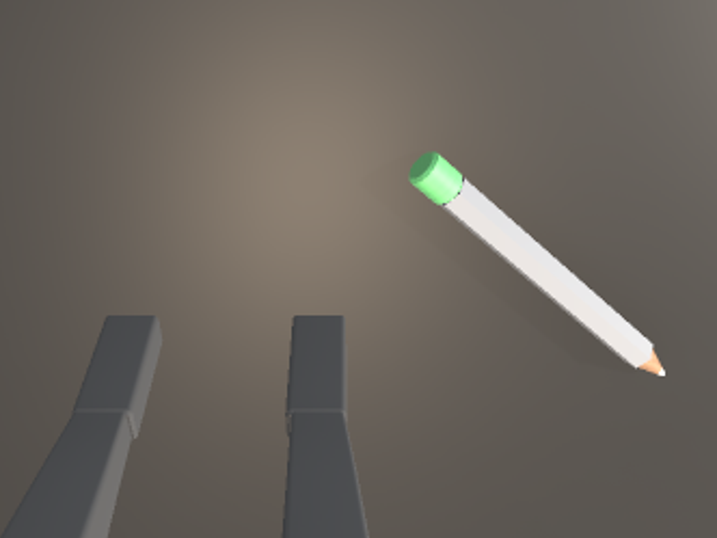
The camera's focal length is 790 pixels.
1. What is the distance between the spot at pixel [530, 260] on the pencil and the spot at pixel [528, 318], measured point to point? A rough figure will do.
~3 cm
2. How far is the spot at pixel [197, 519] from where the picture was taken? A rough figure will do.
~32 cm
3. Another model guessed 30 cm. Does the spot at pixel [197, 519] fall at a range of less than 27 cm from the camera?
No
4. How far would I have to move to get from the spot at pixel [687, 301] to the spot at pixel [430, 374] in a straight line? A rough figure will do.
~9 cm
